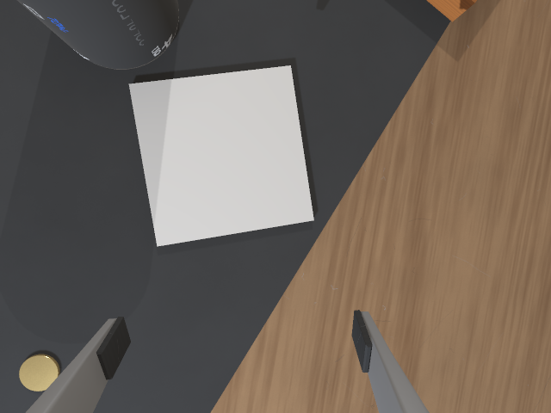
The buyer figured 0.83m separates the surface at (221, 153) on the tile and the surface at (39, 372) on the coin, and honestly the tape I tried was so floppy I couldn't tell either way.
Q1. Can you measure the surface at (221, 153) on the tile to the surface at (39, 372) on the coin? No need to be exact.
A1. 0.18m.

